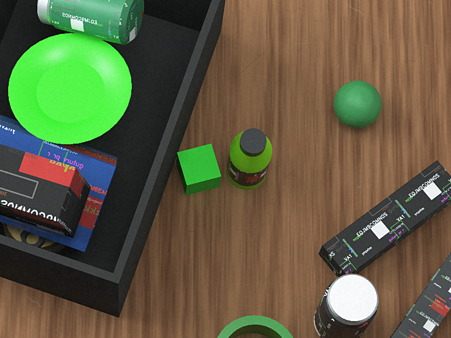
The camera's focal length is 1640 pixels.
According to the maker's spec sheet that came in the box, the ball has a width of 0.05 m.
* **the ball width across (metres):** 0.05
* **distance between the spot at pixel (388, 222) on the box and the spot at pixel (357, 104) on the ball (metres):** 0.13
